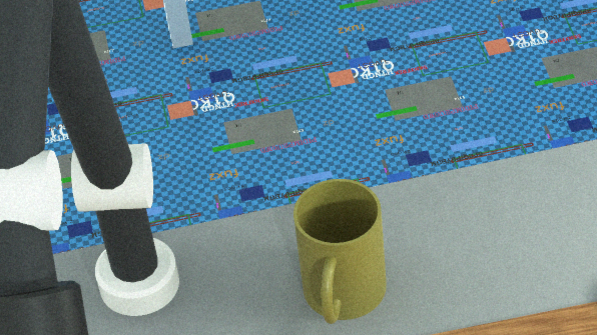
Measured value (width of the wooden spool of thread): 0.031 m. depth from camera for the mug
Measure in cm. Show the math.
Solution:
True size ≈ 7.7 cm
Edges: (298, 255), (383, 244)
Size in pixels = sqrt((383 - 298)^2 + (255 - 244)^2) = 86 px
Focal length ≈ 1700 px
Distance from the camera = focal length * true size / size in pixels = 1700 * 7.7 / 86 = 152.2 cm
